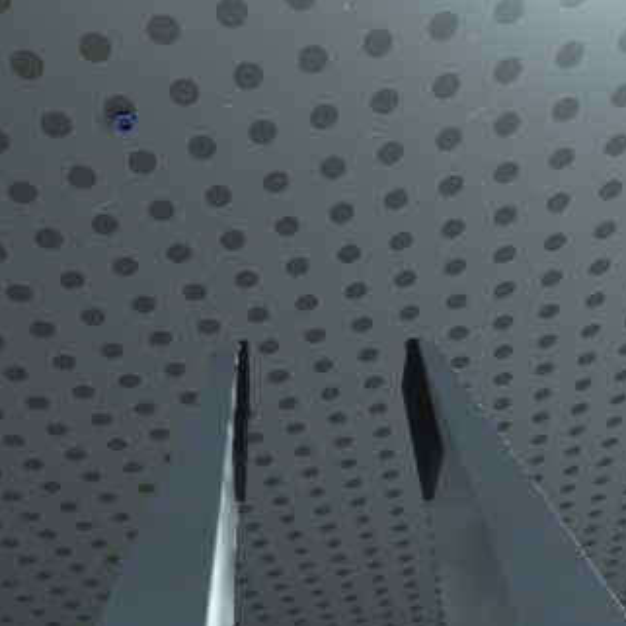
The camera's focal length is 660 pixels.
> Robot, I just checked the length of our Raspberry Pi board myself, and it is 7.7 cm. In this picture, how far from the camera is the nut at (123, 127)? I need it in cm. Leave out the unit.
29.3
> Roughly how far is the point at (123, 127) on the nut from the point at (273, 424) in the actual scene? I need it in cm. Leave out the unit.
25.3
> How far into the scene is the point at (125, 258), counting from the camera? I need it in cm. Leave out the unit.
35
